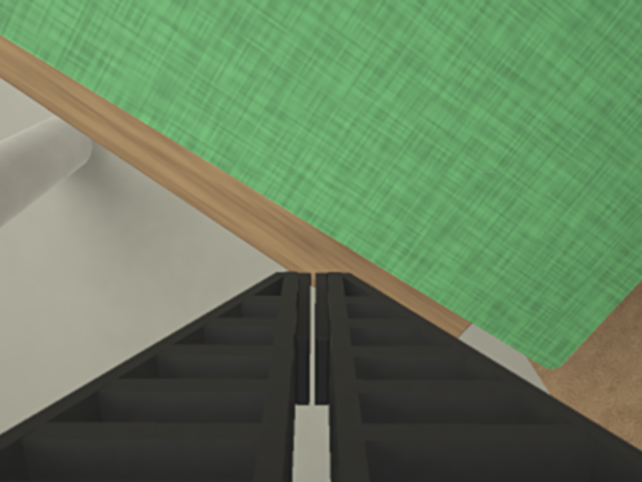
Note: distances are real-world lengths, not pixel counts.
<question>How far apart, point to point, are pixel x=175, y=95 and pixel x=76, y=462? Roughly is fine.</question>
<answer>approx. 34 cm</answer>
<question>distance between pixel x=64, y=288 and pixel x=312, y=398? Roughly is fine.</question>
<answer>approx. 51 cm</answer>
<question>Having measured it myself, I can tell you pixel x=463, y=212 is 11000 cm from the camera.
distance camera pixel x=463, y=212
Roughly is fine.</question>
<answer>It looks closer to 41 cm, so I'd double-check that 11000 cm.</answer>
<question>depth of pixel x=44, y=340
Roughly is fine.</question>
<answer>approx. 113 cm</answer>
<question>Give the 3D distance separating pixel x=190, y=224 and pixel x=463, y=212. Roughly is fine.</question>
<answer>approx. 72 cm</answer>
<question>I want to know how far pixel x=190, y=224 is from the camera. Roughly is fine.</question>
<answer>approx. 105 cm</answer>
